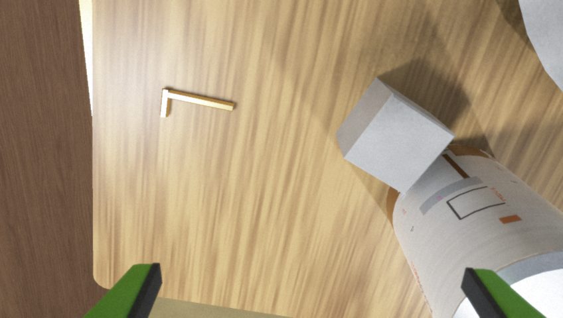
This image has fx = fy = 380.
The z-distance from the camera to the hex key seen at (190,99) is 22 centimeters.
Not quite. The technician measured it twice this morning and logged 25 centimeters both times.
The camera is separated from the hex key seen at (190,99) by 25 centimeters.
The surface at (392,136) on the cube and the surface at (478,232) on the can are 7 centimeters apart.
